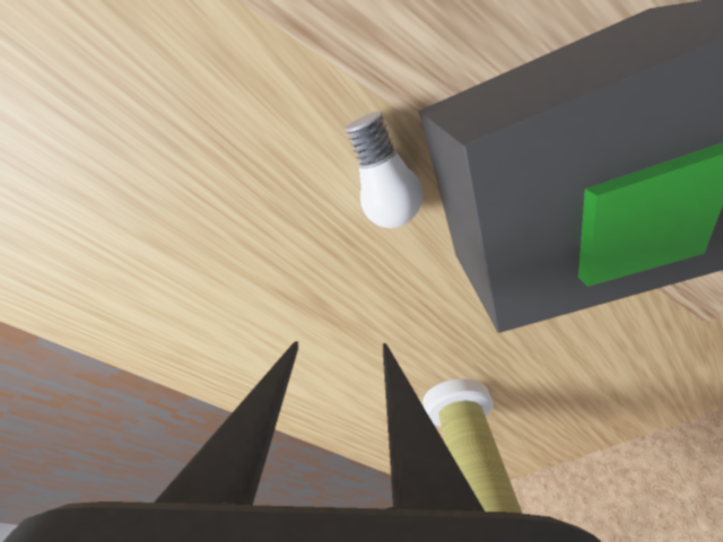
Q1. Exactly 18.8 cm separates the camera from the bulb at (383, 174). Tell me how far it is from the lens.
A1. 18.8 cm.

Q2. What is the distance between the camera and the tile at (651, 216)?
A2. The depth is 13.8 cm.

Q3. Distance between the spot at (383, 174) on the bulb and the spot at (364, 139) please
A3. 2.4 cm

